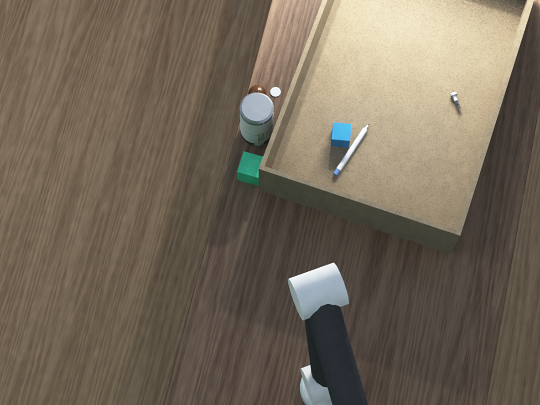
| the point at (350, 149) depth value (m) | 2.41 |
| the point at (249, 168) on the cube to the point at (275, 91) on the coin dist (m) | 0.2 |
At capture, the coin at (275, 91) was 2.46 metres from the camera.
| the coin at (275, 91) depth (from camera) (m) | 2.46 |
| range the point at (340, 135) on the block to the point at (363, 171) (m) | 0.09 |
